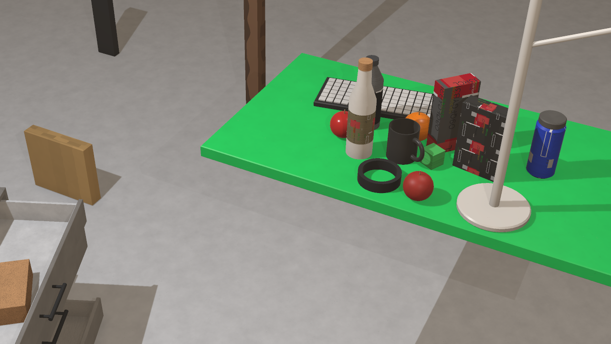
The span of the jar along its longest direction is 0.15 m.
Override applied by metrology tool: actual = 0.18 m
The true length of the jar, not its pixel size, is 0.18 m.
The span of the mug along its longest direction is 0.13 m.
